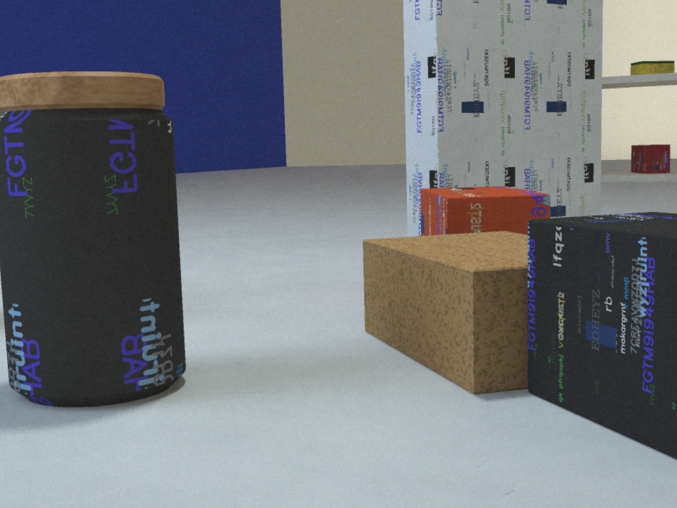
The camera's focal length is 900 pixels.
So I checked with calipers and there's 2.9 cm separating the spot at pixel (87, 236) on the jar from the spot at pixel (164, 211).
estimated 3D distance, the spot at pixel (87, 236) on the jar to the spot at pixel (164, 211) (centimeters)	2.9
